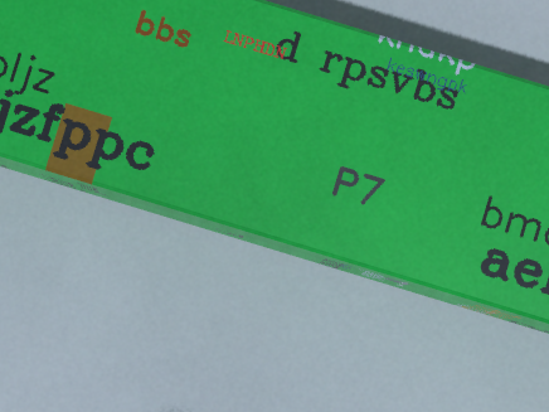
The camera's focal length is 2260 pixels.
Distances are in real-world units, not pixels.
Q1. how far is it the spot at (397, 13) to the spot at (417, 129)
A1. 1.9 inches

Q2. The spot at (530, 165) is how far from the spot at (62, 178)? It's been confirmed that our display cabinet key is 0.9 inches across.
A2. 3.8 inches

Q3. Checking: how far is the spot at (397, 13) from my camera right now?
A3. 19.5 inches

